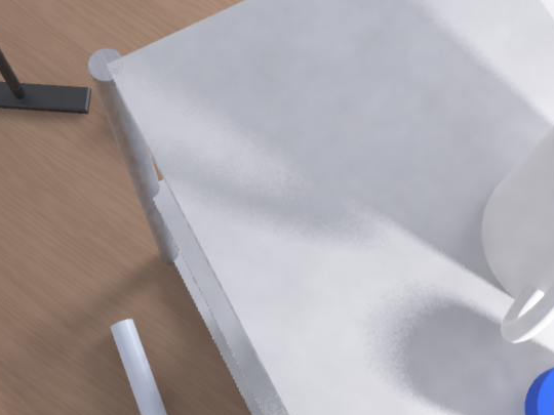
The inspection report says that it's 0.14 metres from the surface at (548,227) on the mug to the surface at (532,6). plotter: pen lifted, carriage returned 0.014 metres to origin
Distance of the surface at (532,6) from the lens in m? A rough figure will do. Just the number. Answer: 0.38
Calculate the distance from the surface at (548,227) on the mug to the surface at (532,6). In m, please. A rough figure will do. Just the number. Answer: 0.14
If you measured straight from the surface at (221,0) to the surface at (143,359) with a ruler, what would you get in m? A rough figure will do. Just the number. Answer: 0.34
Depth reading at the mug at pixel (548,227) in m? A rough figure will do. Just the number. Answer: 0.28
